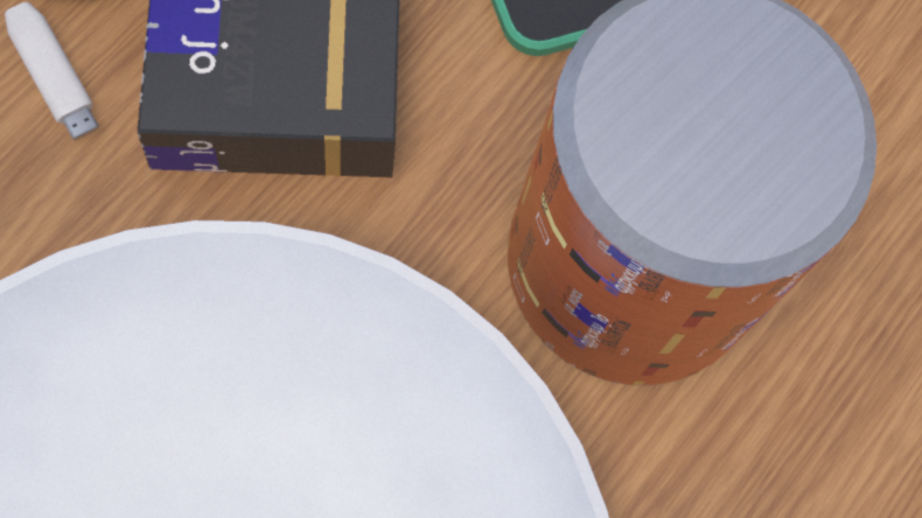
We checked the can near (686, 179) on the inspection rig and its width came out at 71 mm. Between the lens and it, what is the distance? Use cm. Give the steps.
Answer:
Physical size ≈ 7.1 cm (your figure)
Edge pixels: (564, 66), (788, 291)
Size in pixels = √((788 - 564)² + (291 - 66)²) = 317 px
Focal length ≈ 1510 px
Depth = focal length · physical size / size in pixels = 1510 · 7.1 / 317 = 33.8 cm
